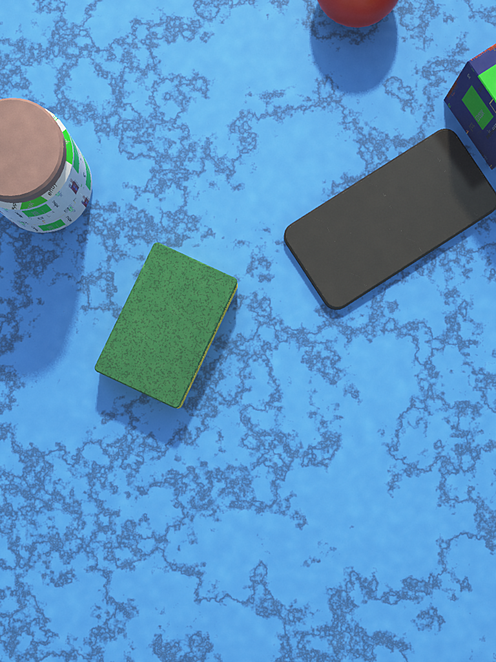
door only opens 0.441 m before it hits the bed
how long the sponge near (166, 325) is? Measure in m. 0.108 m
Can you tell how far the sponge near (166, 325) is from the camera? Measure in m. 0.697 m
